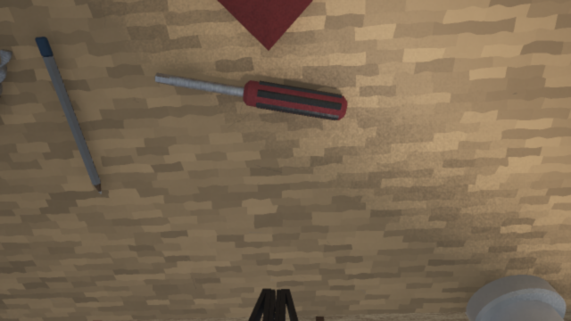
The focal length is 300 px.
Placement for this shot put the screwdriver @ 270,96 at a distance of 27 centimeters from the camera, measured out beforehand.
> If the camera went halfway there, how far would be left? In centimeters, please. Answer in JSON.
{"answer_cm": 13.5}
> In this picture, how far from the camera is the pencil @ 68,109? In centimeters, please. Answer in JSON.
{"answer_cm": 29.6}
